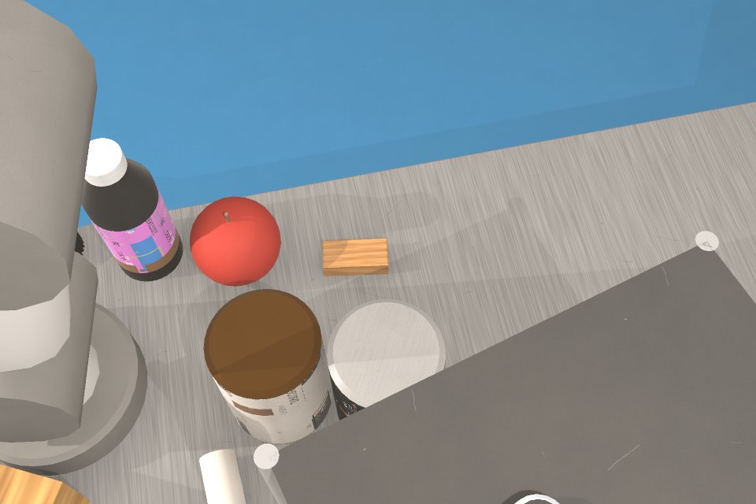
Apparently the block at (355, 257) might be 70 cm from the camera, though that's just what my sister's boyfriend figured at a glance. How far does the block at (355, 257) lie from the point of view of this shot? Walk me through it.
True size ≈ 5.1 cm
Edges: (322, 258), (388, 255)
Size in the image = √((388 - 322)² + (258 - 255)²) = 66 px
Focal length ≈ 870 px
Distance from the camera = focal length · true size / size in the image = 870 · 5.1 / 66 = 67.2 cm
